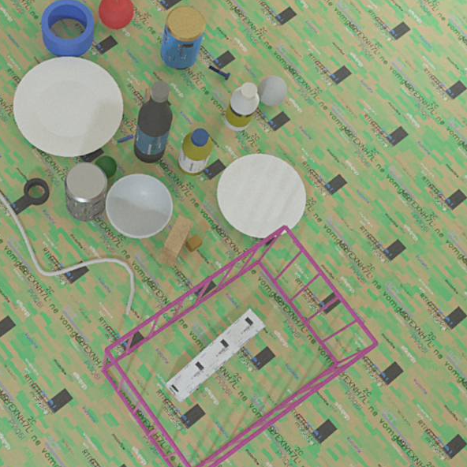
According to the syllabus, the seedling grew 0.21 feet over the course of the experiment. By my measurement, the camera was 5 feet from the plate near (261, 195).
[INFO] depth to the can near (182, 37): 5 feet
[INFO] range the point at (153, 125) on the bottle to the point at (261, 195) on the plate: 1 foot
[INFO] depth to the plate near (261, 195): 5 feet
